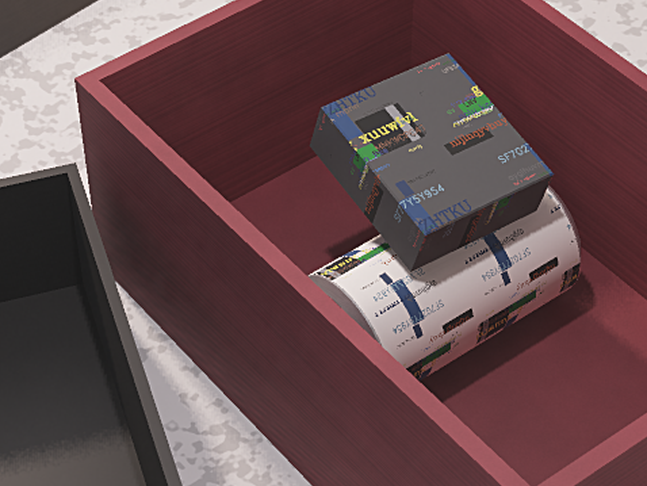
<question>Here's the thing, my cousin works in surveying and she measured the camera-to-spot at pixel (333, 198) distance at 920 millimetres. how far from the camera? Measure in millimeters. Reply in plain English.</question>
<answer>920 millimetres, as you mentioned.</answer>
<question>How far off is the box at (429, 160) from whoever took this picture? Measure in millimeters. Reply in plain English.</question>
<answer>792 millimetres from the camera.</answer>
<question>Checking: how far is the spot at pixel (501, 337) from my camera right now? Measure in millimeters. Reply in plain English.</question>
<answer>The depth is 855 millimetres.</answer>
